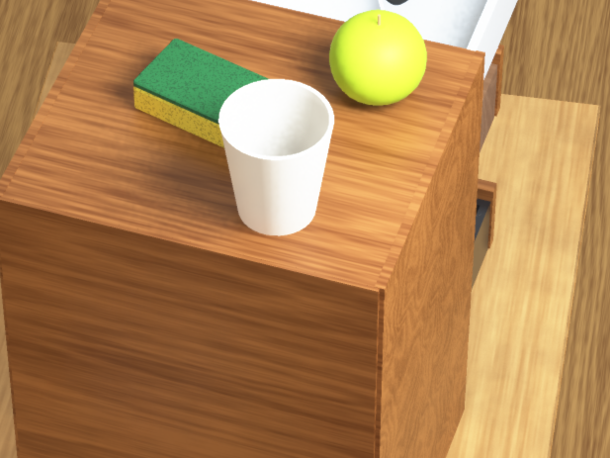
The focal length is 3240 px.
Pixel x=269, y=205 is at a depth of 2.5 metres.
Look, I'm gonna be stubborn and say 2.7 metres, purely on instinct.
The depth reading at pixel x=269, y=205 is 2.5 metres.
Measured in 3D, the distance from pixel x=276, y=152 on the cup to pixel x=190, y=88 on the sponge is 0.1 metres.
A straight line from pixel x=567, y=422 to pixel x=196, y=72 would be 1.5 metres long.
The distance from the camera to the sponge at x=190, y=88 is 2.6 metres.
